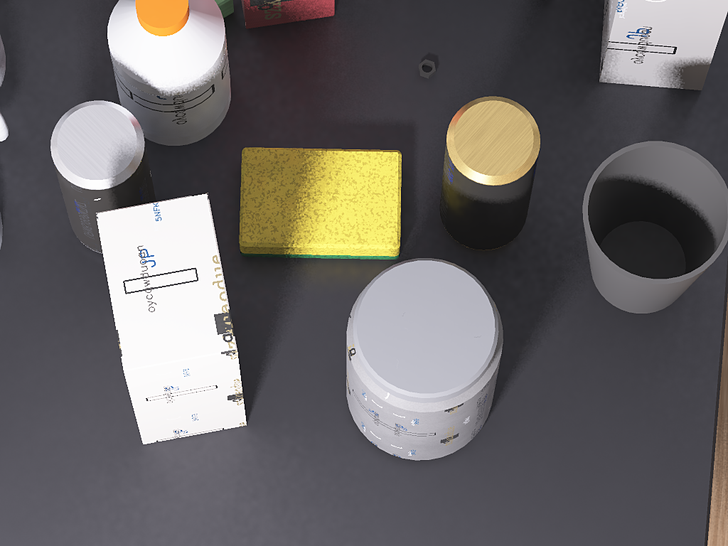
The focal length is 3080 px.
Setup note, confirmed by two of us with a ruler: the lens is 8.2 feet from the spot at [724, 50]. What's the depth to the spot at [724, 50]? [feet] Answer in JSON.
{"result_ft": 8.2}
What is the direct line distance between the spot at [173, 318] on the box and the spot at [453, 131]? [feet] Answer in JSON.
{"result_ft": 0.9}
